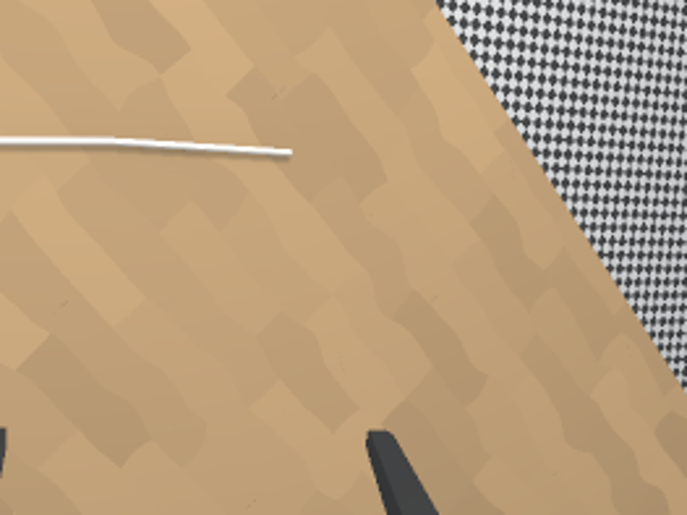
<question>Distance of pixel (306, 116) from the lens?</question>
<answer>45.2 cm</answer>
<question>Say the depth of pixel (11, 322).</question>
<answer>38.2 cm</answer>
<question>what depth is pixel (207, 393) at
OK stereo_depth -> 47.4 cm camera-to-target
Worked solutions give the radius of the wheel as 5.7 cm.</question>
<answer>47.4 cm</answer>
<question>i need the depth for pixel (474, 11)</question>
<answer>151.2 cm</answer>
